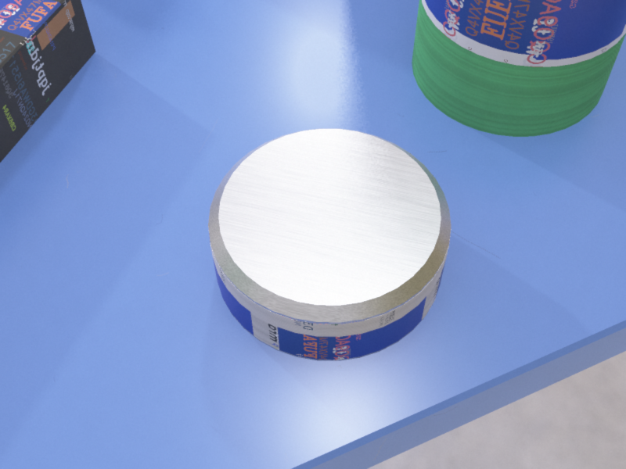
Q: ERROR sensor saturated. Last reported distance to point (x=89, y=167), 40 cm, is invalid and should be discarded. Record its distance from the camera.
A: approximately 33.8 cm
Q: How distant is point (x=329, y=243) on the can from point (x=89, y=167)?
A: approximately 12.3 cm
